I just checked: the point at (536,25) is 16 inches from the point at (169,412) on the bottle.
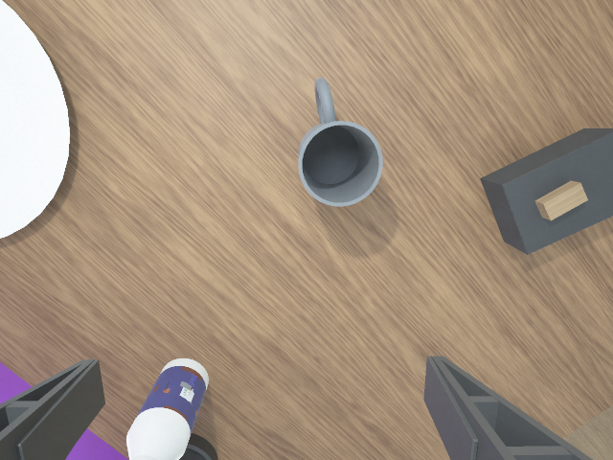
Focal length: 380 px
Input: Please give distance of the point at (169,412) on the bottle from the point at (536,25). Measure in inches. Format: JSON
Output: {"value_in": 16}
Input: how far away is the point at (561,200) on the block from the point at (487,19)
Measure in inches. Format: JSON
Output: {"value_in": 5.7}
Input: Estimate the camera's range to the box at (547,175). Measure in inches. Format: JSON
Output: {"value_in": 11.1}
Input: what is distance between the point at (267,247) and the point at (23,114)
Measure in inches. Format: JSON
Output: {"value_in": 8.5}
